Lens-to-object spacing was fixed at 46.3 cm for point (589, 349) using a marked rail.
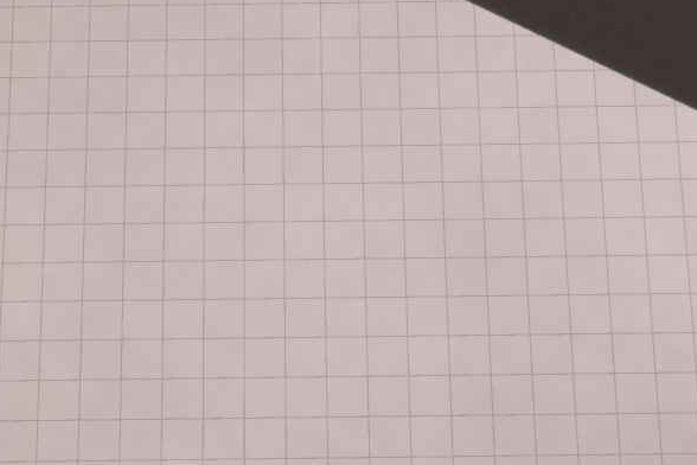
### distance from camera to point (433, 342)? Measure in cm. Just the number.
46.3

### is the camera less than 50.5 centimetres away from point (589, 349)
yep

